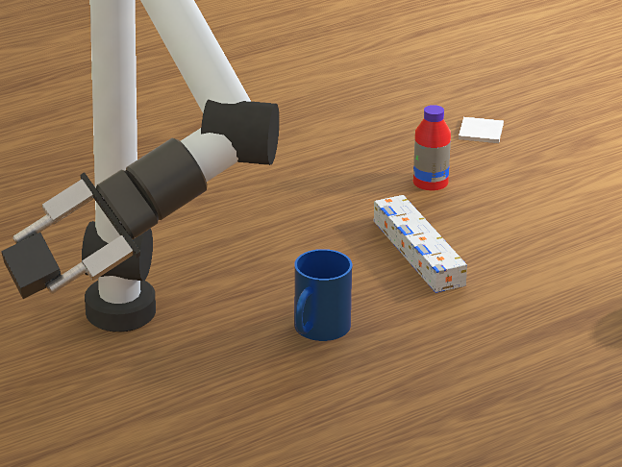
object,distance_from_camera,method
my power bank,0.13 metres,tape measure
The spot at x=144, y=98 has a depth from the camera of 3.06 metres.
